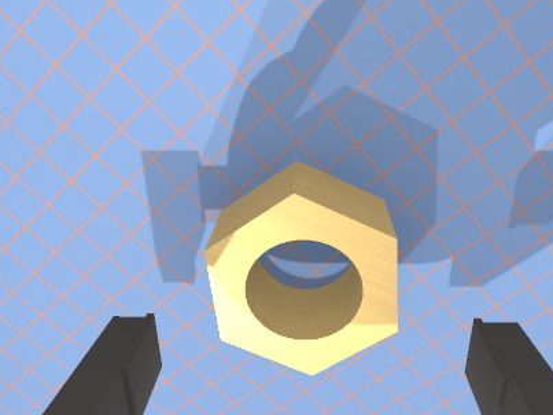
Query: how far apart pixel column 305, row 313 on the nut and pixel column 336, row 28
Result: Approximately 0.063 m.
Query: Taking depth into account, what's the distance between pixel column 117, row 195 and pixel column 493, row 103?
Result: Approximately 0.087 m.
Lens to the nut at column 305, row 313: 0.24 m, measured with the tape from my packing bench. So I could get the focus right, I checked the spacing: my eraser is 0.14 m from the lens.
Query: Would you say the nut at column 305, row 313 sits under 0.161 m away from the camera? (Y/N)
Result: N.
